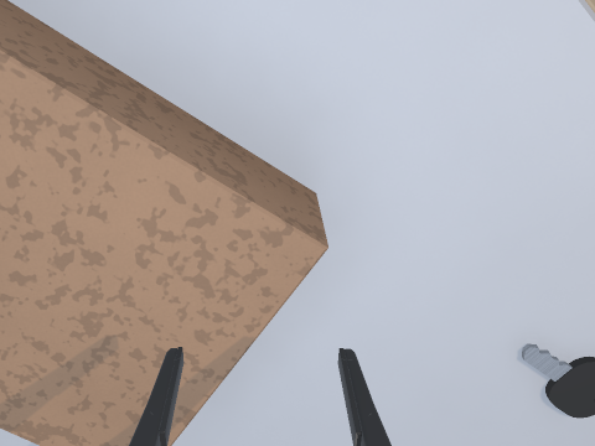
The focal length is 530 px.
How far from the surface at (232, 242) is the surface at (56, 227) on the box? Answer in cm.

4.5 centimetres

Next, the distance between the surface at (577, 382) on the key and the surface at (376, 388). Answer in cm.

7.5 centimetres

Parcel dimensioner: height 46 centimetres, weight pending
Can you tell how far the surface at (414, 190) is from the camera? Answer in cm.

17.8 centimetres

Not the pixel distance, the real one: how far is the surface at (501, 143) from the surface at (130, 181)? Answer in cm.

11.5 centimetres

